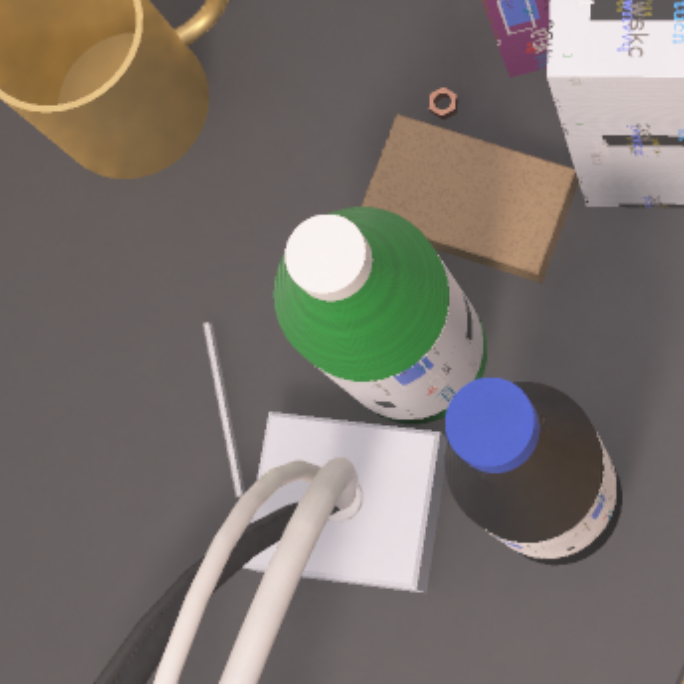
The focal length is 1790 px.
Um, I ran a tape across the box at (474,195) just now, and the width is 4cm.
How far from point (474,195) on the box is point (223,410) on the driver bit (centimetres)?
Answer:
11.1
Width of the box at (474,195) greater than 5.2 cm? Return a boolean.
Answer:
false
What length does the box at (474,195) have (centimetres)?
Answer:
6.7
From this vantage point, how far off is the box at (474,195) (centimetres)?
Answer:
59.9
